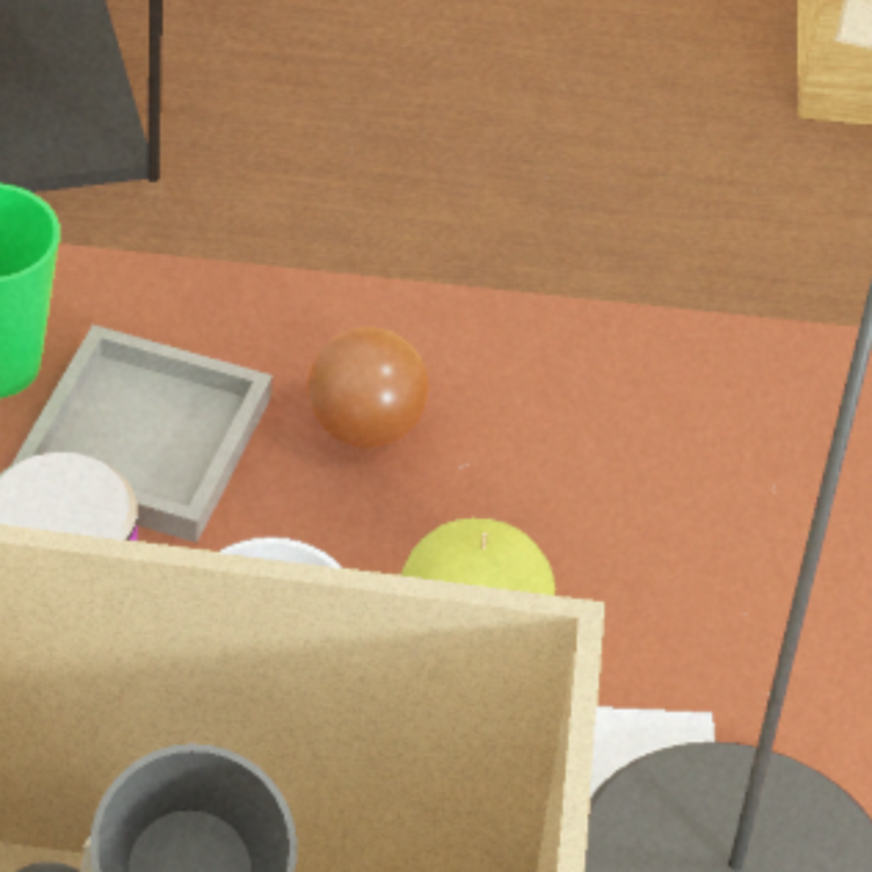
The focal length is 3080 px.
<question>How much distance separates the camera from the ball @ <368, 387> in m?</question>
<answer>around 1.63 metres</answer>
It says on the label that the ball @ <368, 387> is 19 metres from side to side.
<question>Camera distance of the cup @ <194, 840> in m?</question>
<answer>around 1.34 metres</answer>
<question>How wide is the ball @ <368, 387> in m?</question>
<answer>That 19 metres doesn't fit this picture. I'd estimate 0.06 metres.</answer>
